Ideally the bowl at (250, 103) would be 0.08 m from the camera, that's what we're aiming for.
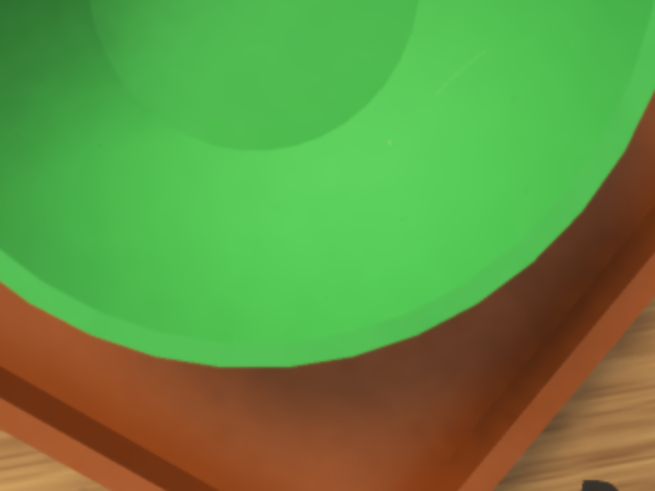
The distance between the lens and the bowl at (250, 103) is 0.1 m.
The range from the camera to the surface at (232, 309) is 0.09 m.
